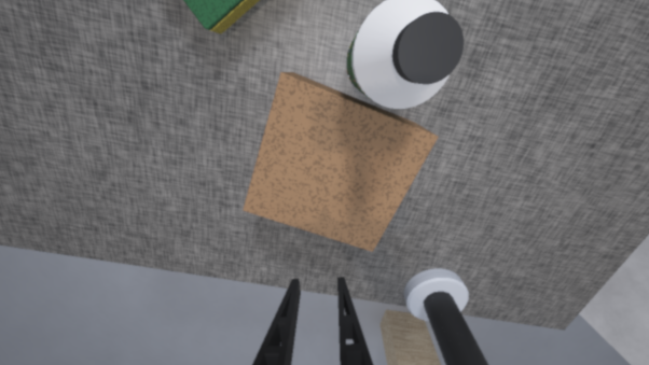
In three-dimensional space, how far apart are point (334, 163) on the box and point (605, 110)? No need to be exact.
I'd say 31 centimeters.
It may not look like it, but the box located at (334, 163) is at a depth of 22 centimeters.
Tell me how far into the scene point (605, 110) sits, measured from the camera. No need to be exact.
26 centimeters.
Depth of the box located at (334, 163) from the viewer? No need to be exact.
It's 22 centimeters.
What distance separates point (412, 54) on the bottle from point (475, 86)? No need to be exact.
Straight line: 19 centimeters.
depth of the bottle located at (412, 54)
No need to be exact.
The camera is 11 centimeters from the bottle located at (412, 54).
